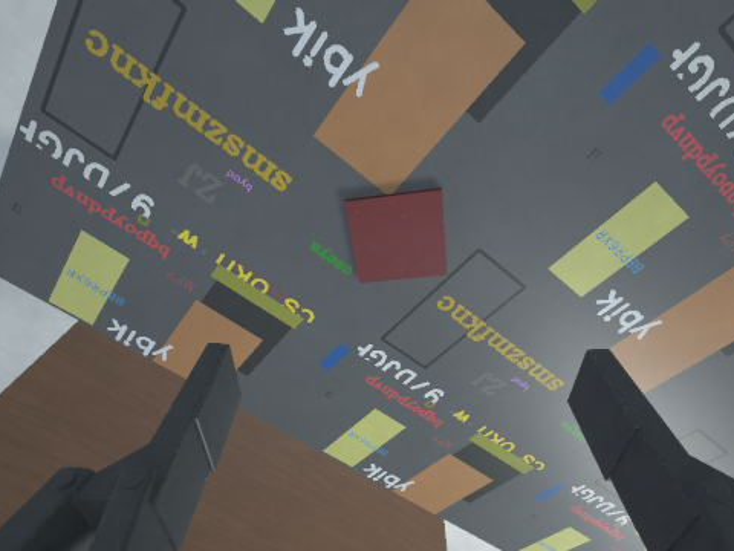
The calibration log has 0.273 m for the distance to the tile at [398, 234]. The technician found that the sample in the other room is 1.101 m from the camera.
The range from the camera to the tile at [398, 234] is 0.273 m.
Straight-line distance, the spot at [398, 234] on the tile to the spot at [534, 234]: 0.089 m.
